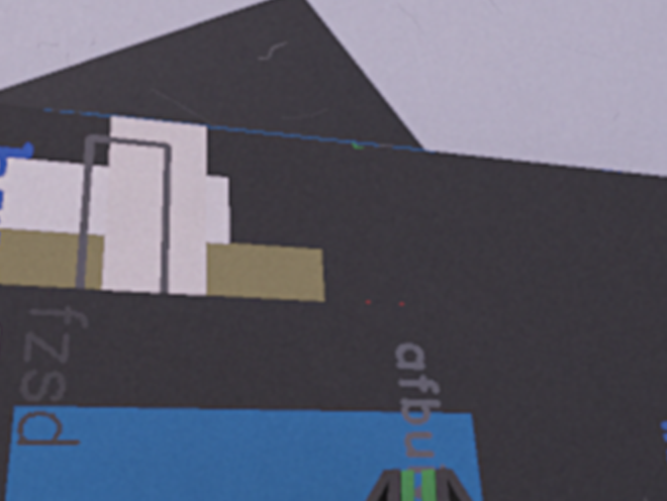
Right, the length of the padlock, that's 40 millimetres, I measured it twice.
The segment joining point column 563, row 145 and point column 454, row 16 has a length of 44 millimetres.
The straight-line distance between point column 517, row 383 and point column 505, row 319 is 13 millimetres.
